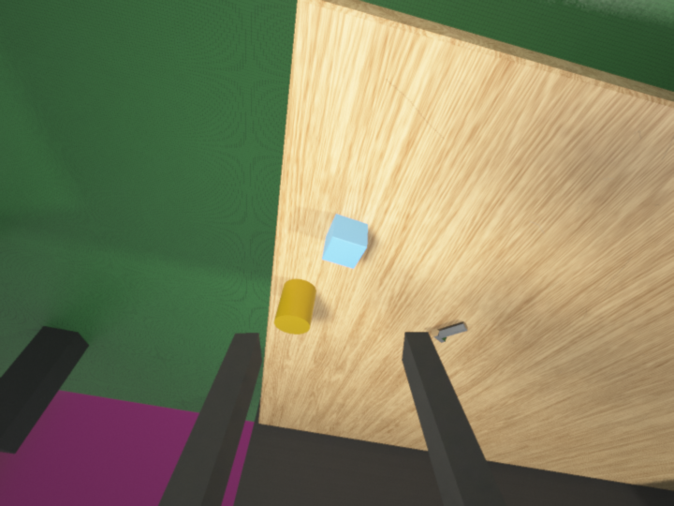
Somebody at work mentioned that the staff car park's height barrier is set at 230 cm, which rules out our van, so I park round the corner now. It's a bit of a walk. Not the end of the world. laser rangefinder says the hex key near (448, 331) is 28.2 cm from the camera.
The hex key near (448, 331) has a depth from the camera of 28.2 cm.
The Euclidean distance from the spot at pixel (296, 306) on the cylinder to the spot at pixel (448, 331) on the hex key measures 14.3 cm.
